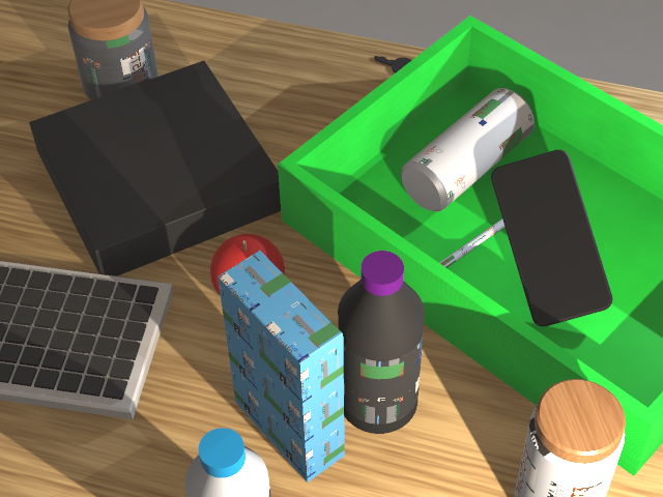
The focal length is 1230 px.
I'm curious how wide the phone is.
about 6.8 centimetres
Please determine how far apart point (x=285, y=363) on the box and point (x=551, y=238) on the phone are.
about 30.1 centimetres
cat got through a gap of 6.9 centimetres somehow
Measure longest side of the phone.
about 14 centimetres
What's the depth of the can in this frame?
about 108.9 centimetres
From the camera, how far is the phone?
about 103.1 centimetres
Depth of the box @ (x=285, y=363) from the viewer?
about 84 centimetres
